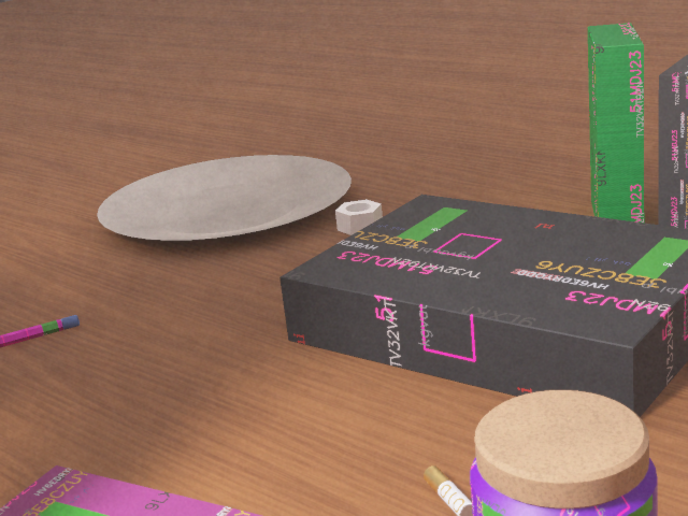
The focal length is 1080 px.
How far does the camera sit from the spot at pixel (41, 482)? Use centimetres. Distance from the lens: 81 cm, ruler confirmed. 81
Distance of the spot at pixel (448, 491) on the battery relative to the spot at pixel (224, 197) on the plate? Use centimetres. 81.1
